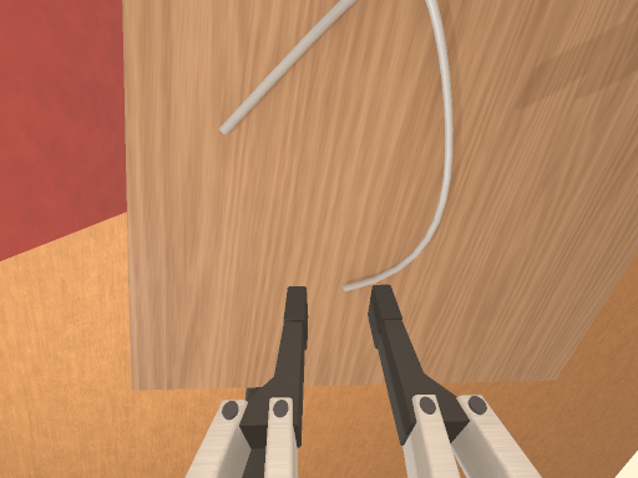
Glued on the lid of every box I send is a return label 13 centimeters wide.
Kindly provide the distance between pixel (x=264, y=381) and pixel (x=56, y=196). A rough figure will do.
60 centimeters
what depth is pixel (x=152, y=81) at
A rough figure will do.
17 centimeters
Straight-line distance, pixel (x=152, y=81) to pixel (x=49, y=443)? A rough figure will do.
197 centimeters
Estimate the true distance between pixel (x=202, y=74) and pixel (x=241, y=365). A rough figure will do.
27 centimeters
